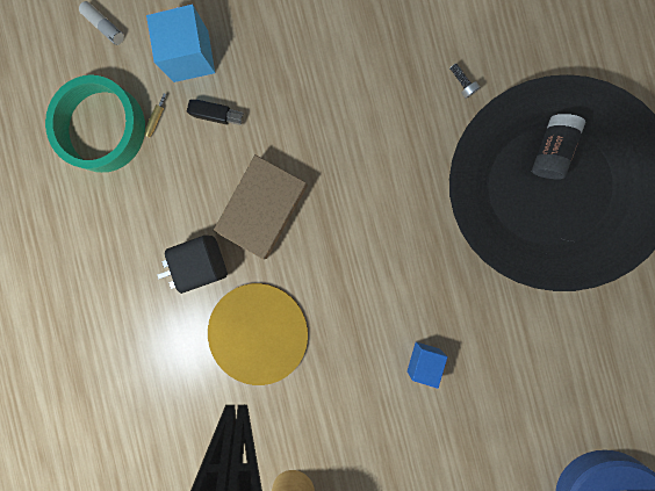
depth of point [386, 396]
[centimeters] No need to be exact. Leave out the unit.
38
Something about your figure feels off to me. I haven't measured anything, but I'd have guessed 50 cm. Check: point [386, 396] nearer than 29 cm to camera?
No.
